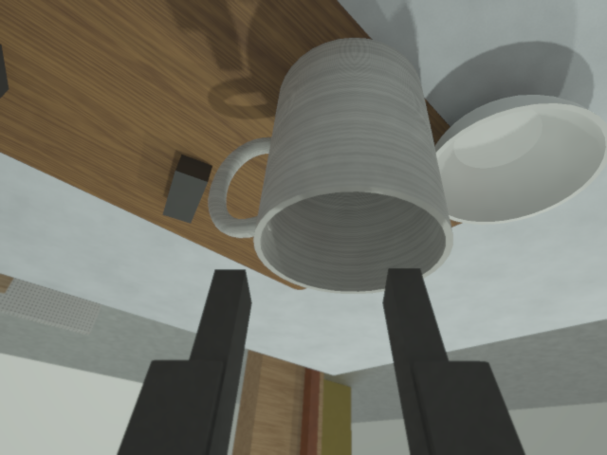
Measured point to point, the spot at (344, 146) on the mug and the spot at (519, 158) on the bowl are 7 inches apart.
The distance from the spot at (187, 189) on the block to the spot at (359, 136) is 7 inches.
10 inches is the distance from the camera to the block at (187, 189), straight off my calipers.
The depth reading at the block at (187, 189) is 10 inches.
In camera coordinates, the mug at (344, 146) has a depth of 5 inches.
